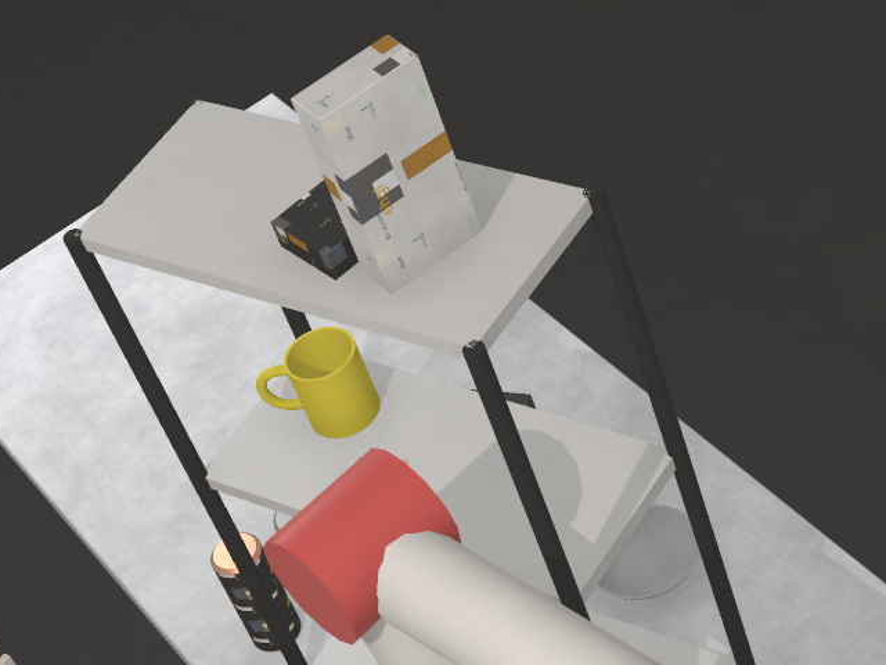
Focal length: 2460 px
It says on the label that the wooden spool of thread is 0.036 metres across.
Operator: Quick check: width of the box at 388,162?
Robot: 0.1 metres
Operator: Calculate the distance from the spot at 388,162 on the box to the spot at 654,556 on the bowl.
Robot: 0.76 metres
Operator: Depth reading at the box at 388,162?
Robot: 1.82 metres
